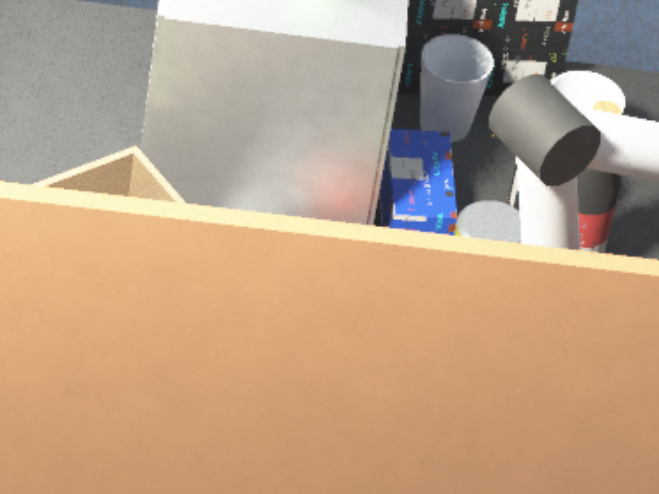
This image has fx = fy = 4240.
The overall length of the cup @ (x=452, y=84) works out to 0.3 feet.
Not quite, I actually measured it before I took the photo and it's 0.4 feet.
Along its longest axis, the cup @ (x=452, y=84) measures 0.4 feet.
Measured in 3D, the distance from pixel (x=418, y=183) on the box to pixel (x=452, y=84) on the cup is 0.6 feet.
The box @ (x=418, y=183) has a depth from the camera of 16.8 feet.
